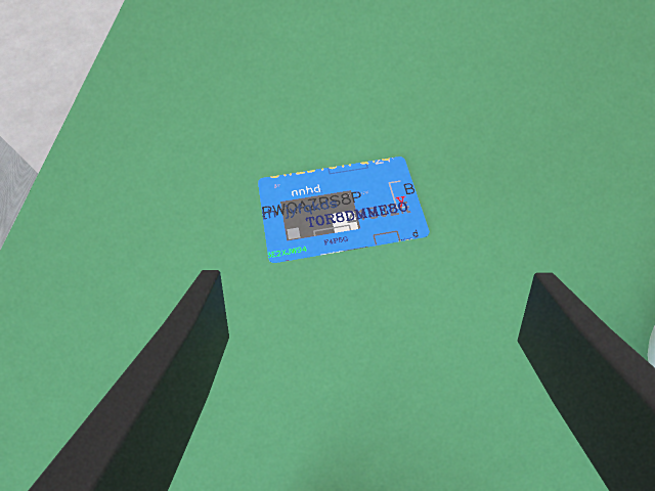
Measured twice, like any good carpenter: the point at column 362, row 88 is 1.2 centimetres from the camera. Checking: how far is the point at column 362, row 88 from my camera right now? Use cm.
About 27.4 centimetres, going by the photo. Is 1.2 centimetres a typo?
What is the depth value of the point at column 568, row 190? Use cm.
23.6 centimetres
